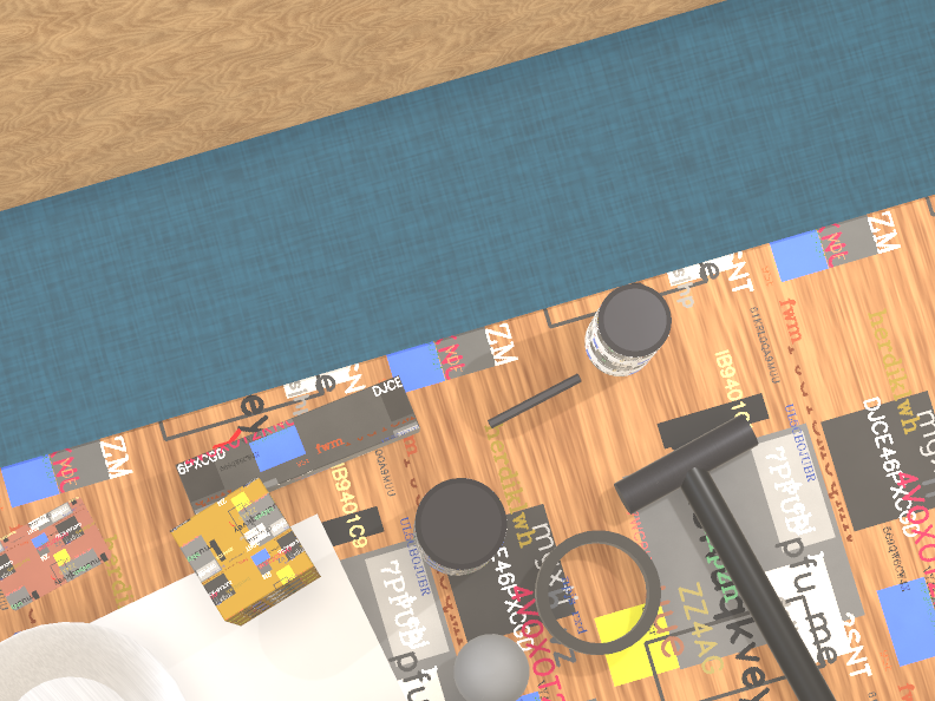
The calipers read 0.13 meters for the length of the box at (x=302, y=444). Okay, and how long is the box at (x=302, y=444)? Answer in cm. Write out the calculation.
Real span = 13.0 cm (given)
No estimate is needed, so the answer is 13.0 cm.
